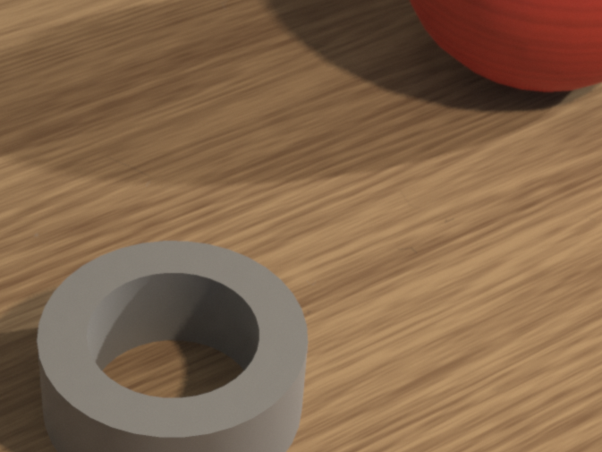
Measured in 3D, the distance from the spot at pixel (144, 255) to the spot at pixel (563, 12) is 109 mm.
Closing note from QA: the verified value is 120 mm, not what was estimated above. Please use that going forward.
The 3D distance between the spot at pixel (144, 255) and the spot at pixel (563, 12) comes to 120 mm.
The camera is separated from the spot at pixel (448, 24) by 394 mm.
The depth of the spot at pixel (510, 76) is 399 mm.
